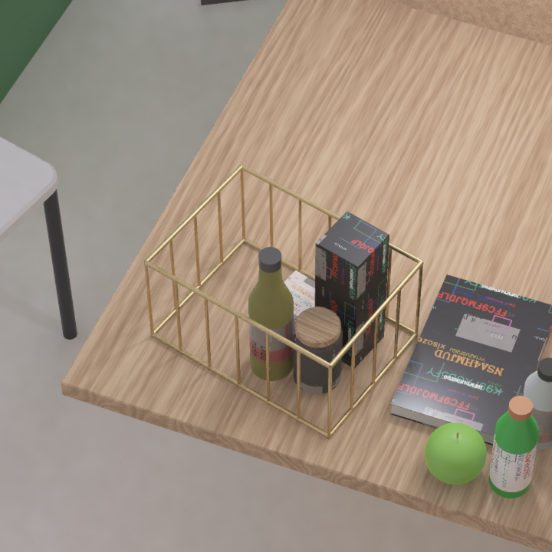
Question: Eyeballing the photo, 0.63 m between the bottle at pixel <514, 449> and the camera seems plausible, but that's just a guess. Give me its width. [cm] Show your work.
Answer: Depth ≈ 248.9 cm
Edge pixels: (493, 443), (535, 450)
Apparent size = √((535 − 493)² + (450 − 443)²) = 43 px
Focal length ≈ 1950 px
True size = depth × apparent size ÷ focal length = 248.9 × 43 ÷ 1950 = 5.5 cm
